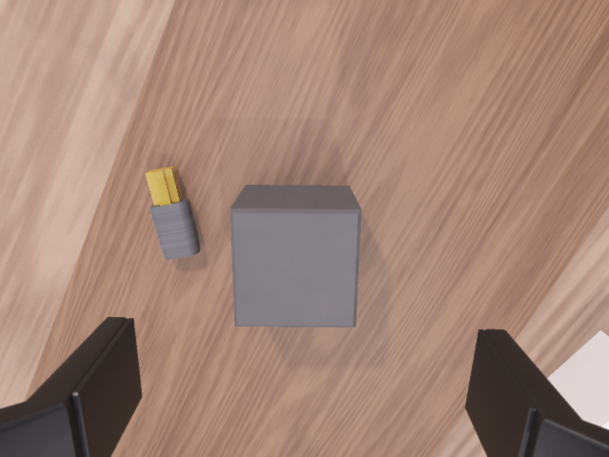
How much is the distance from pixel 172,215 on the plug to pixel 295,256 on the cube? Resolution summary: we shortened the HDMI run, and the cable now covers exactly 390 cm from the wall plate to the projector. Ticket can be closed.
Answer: 6.5 cm
